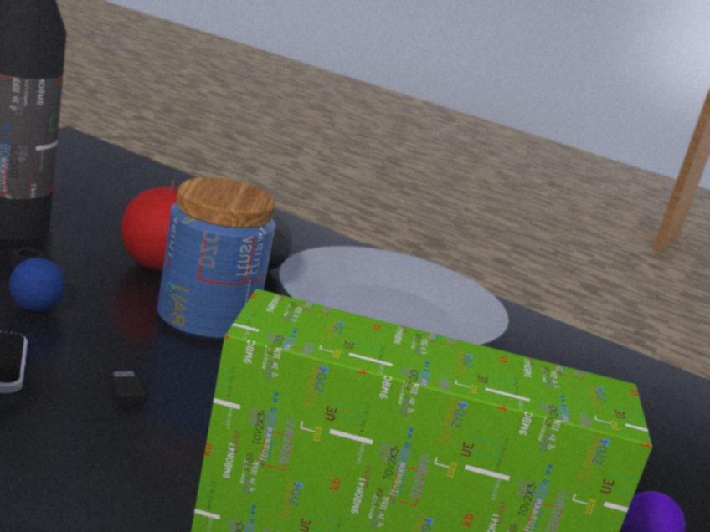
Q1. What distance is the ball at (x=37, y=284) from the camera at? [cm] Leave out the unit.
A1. 75.8

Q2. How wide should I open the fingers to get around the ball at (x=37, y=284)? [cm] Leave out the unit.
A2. 4.1

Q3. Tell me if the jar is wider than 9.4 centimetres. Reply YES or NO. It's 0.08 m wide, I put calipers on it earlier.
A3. NO

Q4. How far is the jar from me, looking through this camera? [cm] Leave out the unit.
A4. 75.2

